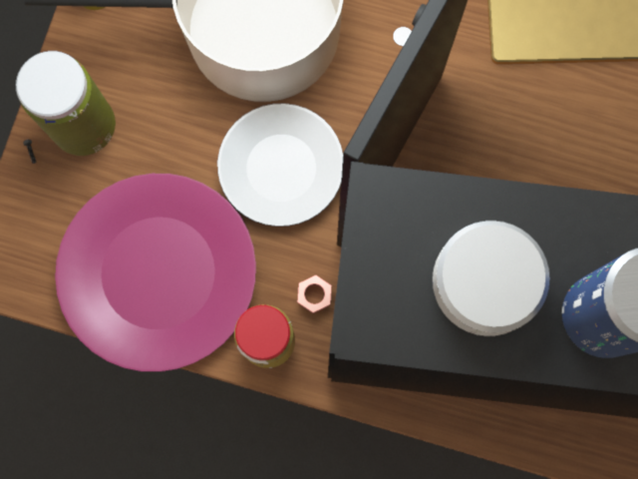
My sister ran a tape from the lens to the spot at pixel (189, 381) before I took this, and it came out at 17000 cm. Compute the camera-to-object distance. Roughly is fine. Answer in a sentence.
17000 cm can't be right. It looks like about 187 cm.
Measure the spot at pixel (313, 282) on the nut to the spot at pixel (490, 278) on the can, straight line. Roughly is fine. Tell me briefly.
Roughly 45 cm.
